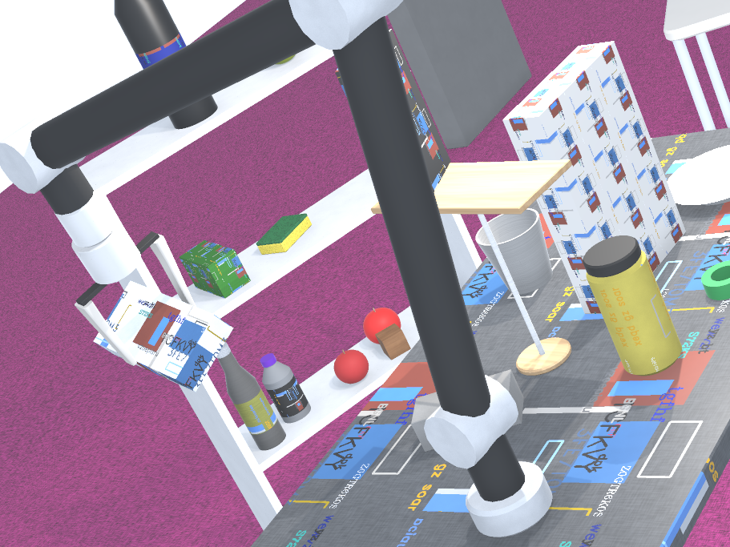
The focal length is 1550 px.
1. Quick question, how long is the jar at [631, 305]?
0.16 m
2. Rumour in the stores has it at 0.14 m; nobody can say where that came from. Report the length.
0.16 m
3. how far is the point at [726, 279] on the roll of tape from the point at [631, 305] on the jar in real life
0.17 m
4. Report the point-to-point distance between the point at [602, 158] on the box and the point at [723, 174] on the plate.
0.29 m
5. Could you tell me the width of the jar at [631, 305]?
0.07 m
